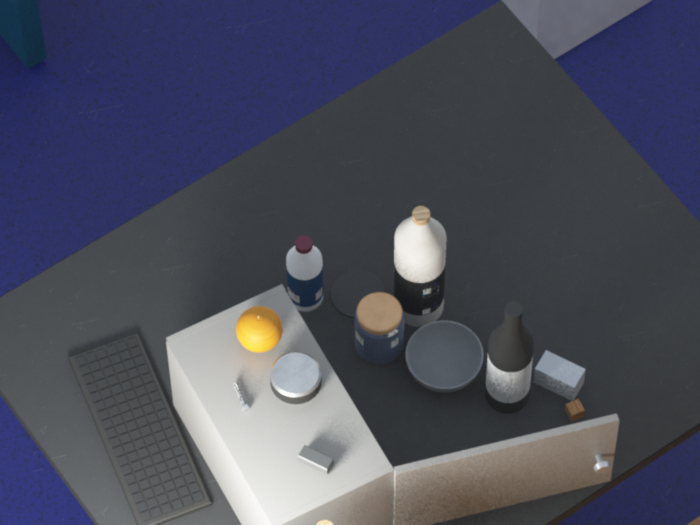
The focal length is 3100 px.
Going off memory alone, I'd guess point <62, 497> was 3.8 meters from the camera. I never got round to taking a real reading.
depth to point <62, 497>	6.2 meters
